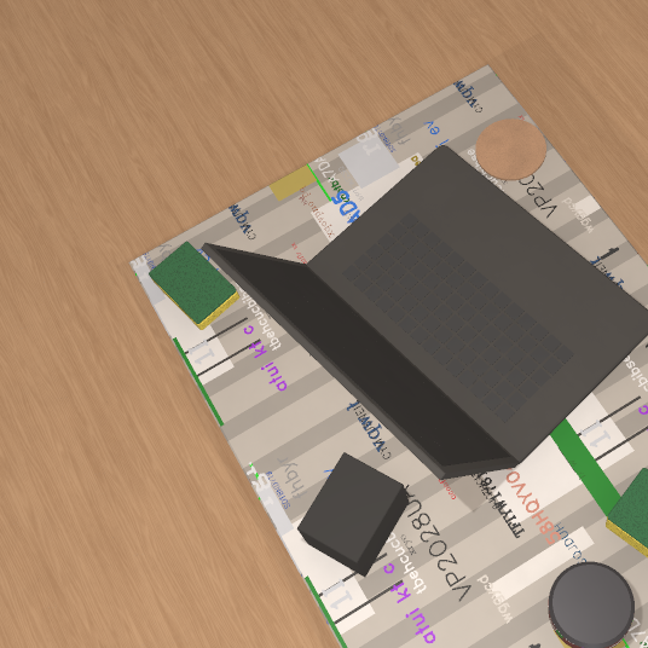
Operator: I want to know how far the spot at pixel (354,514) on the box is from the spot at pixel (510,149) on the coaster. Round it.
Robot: 0.5 m.
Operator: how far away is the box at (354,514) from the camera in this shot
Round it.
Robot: 1.2 m.
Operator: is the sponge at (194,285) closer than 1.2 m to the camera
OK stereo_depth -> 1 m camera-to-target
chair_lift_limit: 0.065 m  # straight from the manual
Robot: Yes.
